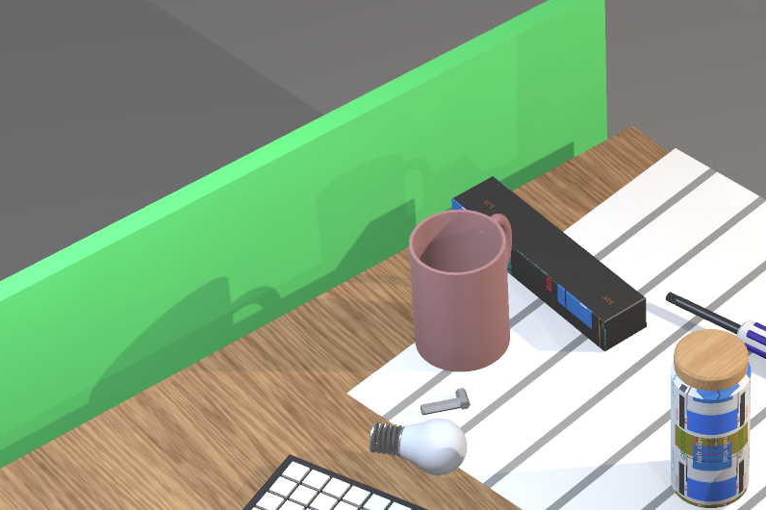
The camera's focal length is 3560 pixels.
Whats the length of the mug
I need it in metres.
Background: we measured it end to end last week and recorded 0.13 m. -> I'll go with the given 0.13 m.
